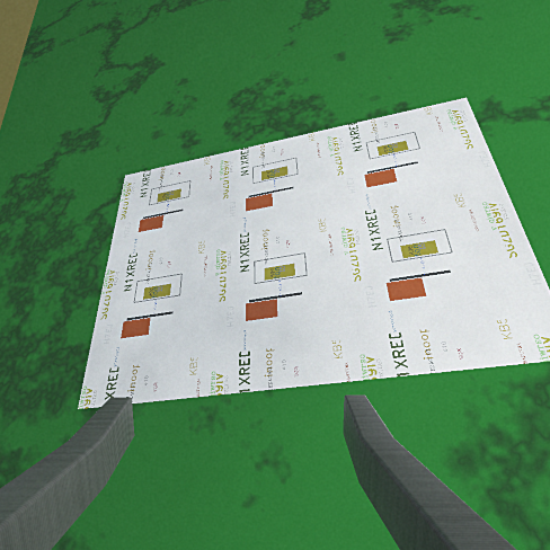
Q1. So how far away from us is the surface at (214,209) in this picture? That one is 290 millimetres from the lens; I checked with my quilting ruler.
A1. 290 millimetres

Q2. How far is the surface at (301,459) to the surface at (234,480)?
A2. 35 millimetres

